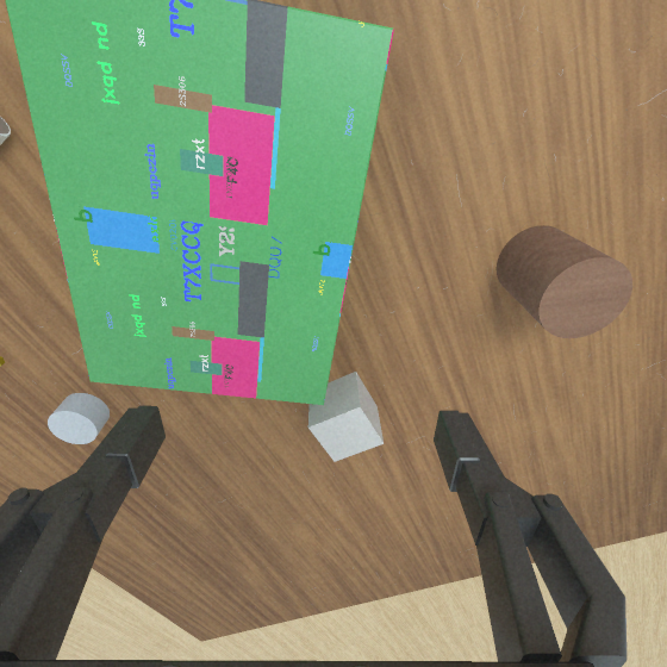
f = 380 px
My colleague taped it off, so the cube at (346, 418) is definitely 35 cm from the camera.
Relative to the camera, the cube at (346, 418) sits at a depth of 35 cm.
